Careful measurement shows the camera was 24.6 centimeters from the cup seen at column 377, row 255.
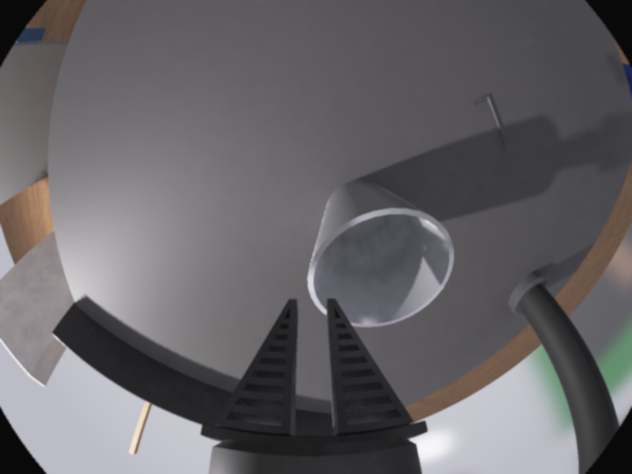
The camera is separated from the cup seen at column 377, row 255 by 24.6 centimeters.
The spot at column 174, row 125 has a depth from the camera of 20.1 centimeters.
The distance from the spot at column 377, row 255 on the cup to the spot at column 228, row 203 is 18.7 centimeters.
